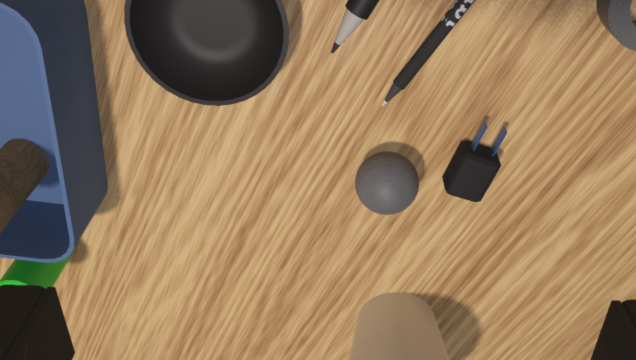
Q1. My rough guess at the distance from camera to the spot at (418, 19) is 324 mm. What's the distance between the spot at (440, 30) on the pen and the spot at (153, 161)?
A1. 203 mm.

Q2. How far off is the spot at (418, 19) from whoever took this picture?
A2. 344 mm.

